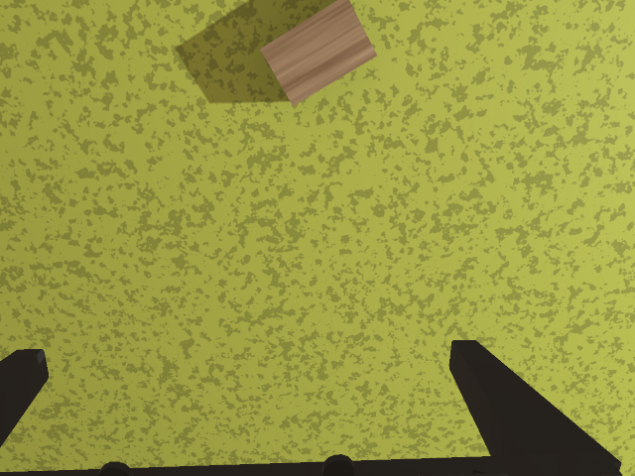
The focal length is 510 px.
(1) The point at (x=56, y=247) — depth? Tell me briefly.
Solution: 16.9 inches or so.
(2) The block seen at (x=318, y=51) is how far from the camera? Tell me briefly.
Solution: I'd say 13.7 inches.
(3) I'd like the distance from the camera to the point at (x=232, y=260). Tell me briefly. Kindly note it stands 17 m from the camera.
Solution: About 17.2 inches, going by the photo. Is 17 m a typo?
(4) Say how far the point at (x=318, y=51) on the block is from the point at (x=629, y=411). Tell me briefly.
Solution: Somewhere around 17.8 inches.
